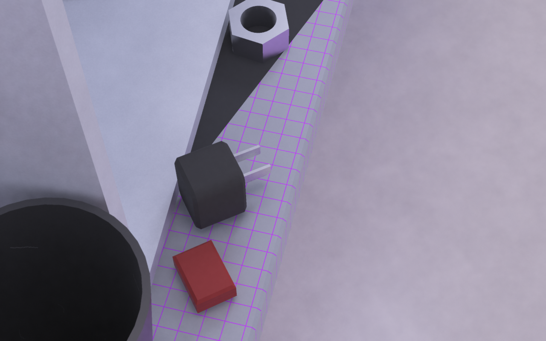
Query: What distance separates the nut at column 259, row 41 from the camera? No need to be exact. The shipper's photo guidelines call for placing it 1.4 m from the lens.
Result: about 0.5 m
